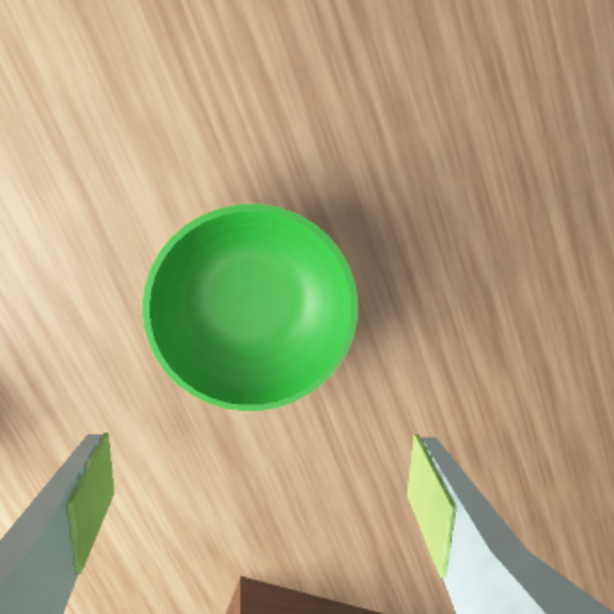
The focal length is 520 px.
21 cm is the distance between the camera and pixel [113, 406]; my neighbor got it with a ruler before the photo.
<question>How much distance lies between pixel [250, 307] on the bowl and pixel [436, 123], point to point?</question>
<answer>approx. 9.8 cm</answer>
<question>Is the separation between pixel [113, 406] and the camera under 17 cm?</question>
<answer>no</answer>
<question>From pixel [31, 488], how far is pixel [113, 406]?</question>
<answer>approx. 5.5 cm</answer>
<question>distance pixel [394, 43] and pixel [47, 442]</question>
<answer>approx. 20.8 cm</answer>
